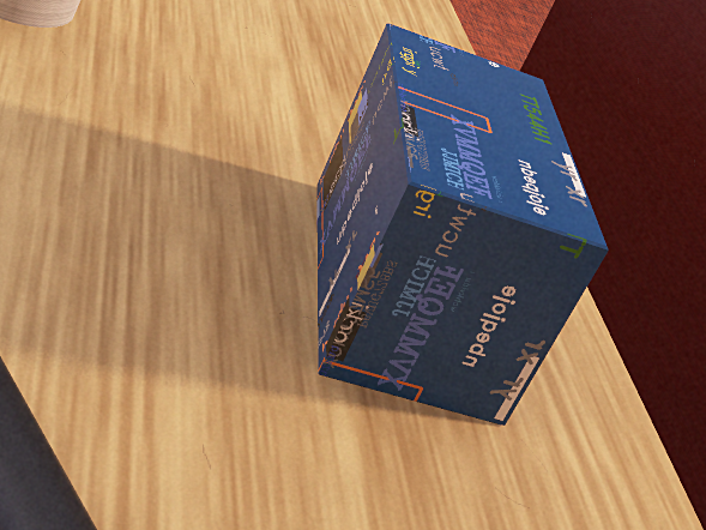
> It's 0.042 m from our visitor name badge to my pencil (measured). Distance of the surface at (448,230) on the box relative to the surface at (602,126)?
I'd say 0.943 m.
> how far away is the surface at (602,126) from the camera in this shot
Its depth is about 1.247 m.
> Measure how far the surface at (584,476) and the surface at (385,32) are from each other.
Looks like 0.174 m.
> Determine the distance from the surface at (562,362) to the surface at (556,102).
About 0.968 m.
